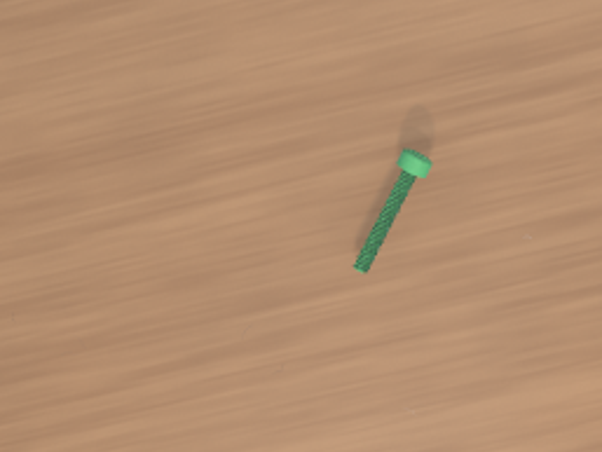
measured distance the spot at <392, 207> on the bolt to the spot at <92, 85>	0.111 m.
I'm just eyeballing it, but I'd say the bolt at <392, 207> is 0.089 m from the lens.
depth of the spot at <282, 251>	0.408 m.
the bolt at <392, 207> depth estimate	0.393 m.
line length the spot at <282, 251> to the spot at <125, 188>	0.059 m.
